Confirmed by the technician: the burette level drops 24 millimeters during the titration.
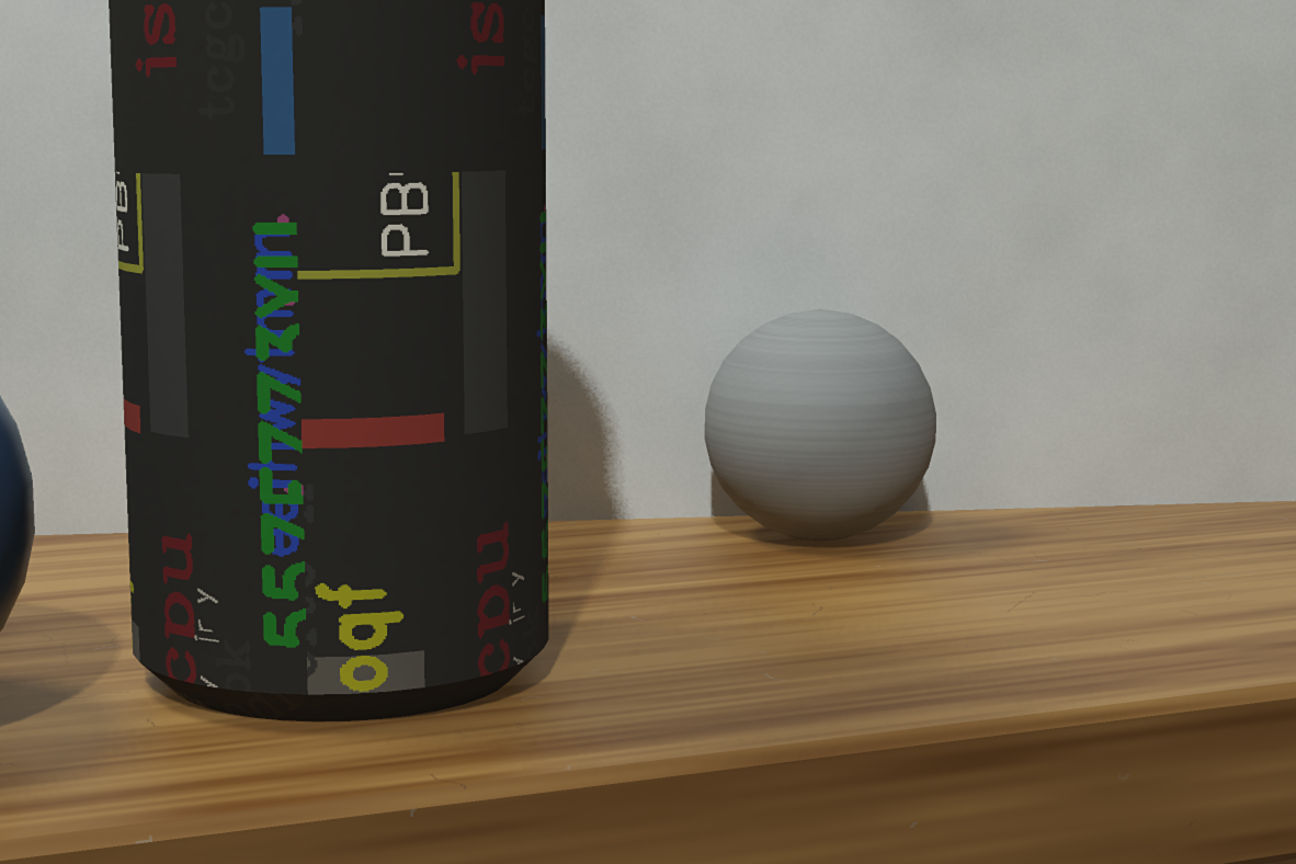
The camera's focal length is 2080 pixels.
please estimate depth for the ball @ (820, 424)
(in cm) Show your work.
Physical size ≈ 4.8 cm
Endpoints: (705, 424), (935, 424)
Apparent size = 935 - 705 = 230 px
Depth = focal length * physical size / apparent size = 2080 * 4.8 / 230 = 43.4 cm
